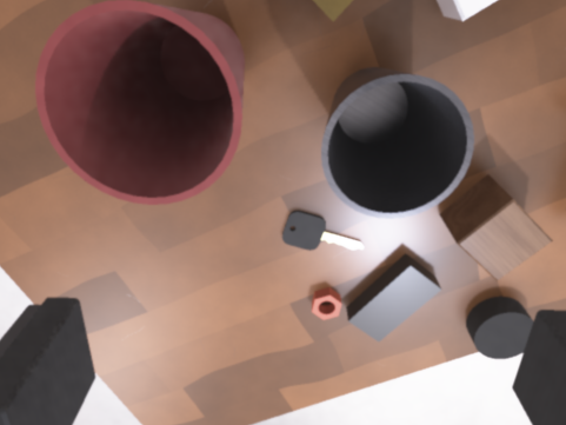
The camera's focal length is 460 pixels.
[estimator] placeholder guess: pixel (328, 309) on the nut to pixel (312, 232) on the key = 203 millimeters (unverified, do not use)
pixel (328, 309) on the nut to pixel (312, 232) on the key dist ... 65 millimeters
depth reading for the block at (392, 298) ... 316 millimeters
